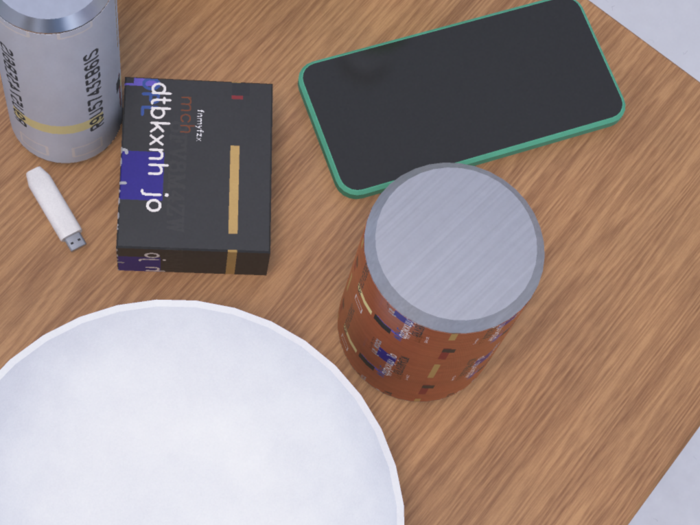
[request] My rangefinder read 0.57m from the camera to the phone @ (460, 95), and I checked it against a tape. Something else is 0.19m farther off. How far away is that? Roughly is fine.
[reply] That would be 0.76m.
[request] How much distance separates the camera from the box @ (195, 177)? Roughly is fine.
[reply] 0.53m from the camera.
